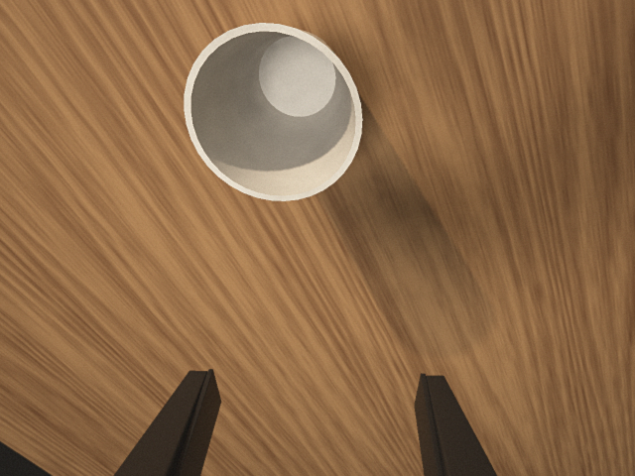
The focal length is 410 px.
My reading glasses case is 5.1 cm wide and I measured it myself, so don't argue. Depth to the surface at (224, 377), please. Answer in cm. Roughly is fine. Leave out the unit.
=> 44
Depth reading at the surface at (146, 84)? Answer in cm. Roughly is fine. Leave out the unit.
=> 29
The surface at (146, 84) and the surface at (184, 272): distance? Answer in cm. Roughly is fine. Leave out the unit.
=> 16
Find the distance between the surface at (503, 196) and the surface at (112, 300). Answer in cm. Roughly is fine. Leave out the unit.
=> 36
